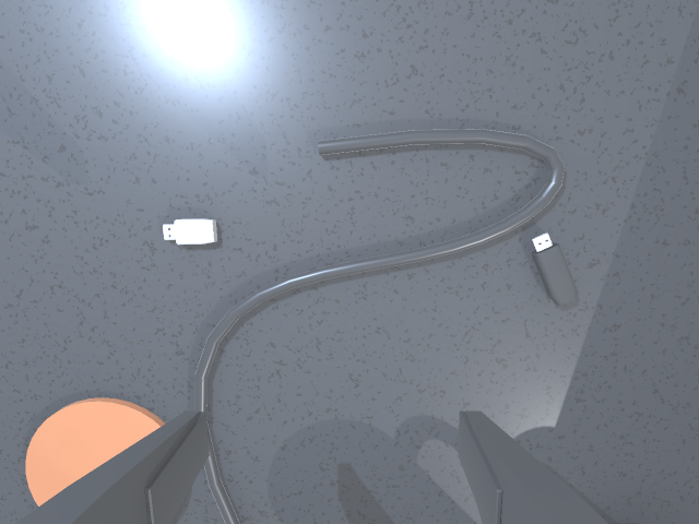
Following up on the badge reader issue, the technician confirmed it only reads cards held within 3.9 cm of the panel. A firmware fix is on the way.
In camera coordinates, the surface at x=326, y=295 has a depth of 20.5 cm.
